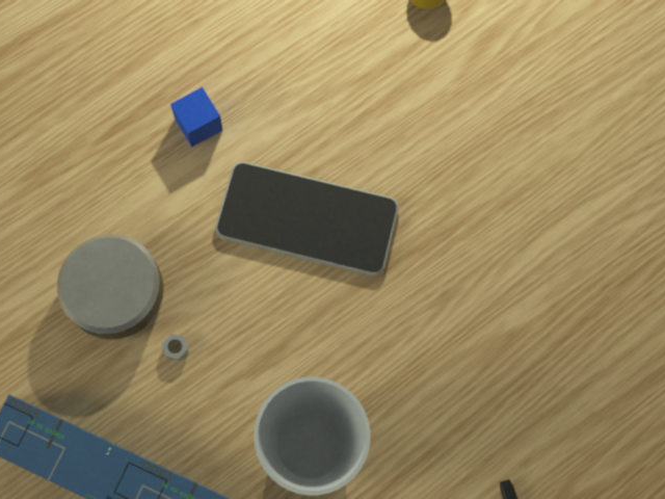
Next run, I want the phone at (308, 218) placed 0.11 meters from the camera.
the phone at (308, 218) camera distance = 0.81 meters.
